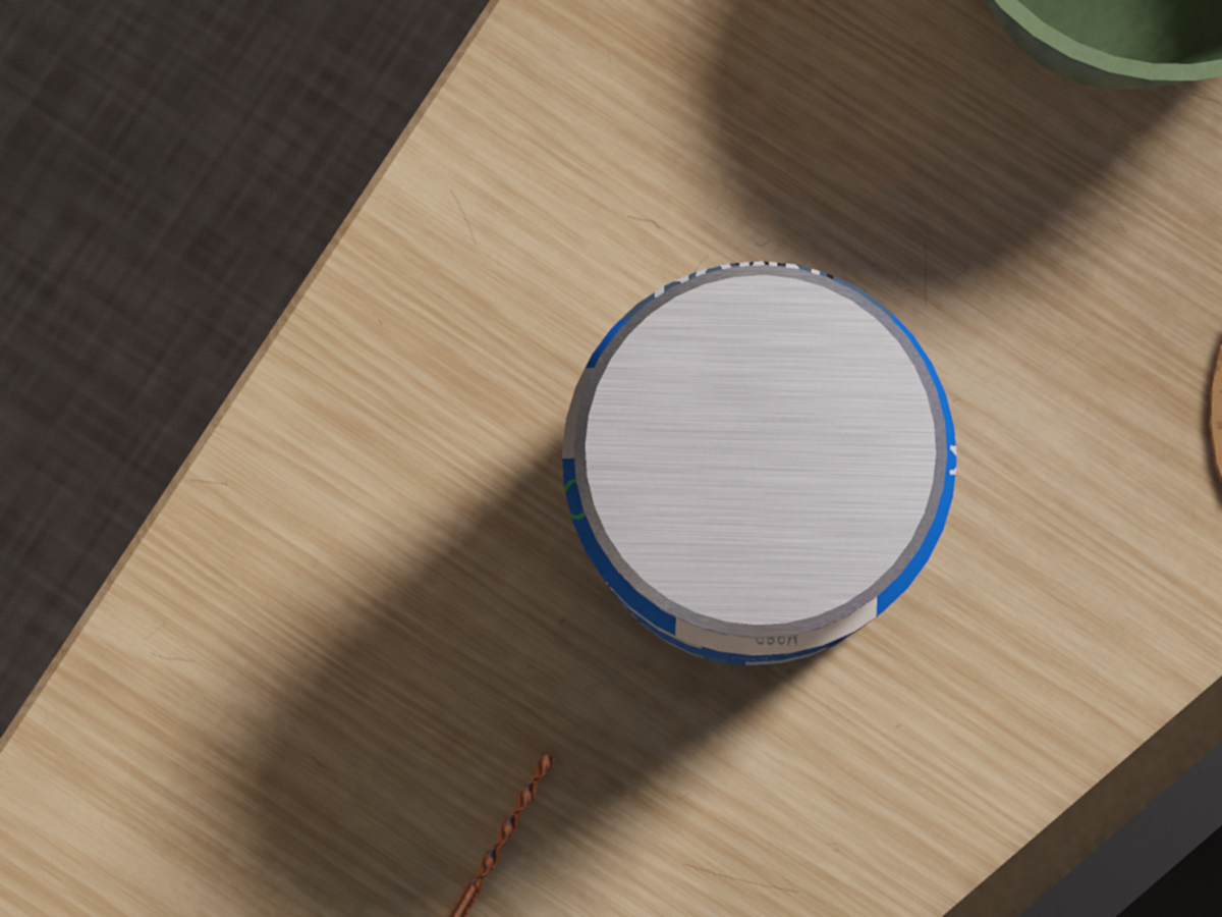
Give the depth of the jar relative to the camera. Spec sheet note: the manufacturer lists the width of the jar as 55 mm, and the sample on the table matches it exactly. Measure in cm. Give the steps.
Actual span = 5.5 cm (given)
Endpoints: (596, 568), (923, 349)
Apparent span = √((923 - 596)² + (568 - 349)²) = 394 px
Focal length ≈ 4010 px
Depth = focal length × actual span / apparent span = 4010 × 5.5 / 394 = 56.0 cm
